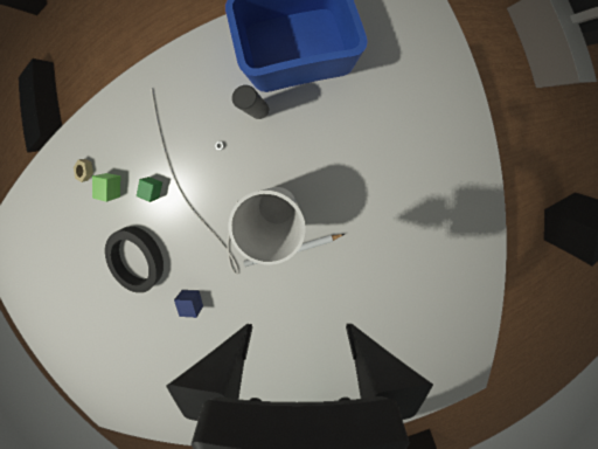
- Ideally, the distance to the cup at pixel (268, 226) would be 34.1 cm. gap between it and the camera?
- 30.6 cm.
